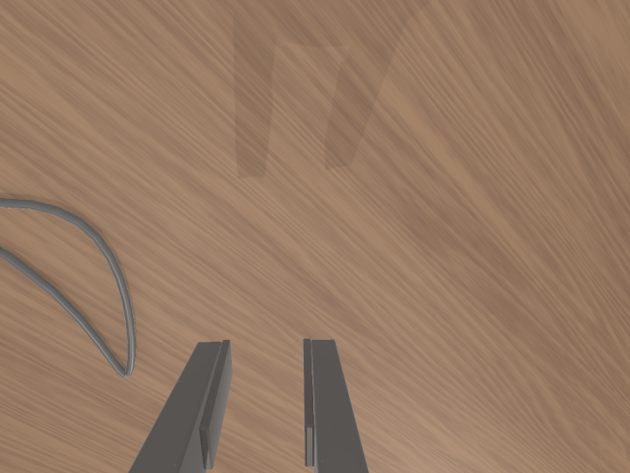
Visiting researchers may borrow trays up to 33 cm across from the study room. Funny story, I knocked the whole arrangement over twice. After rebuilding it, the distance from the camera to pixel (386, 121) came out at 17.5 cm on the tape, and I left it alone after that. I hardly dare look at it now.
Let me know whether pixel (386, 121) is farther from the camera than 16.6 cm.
Yes
